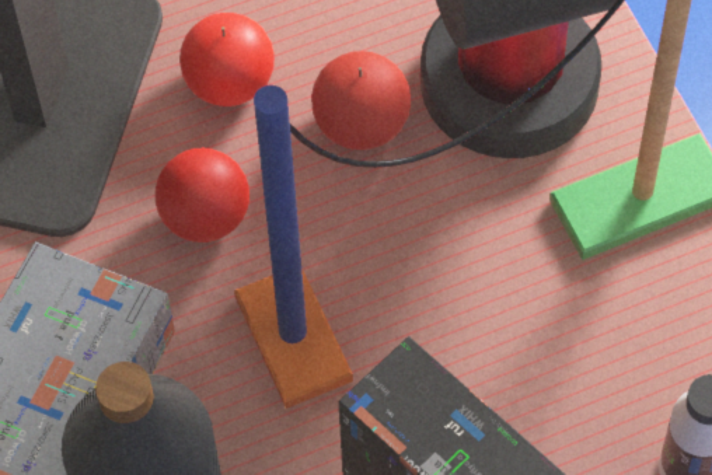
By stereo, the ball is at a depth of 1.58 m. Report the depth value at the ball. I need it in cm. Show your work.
Distance: about 158.0 cm (as stated)
So the depth is 158.0 cm.
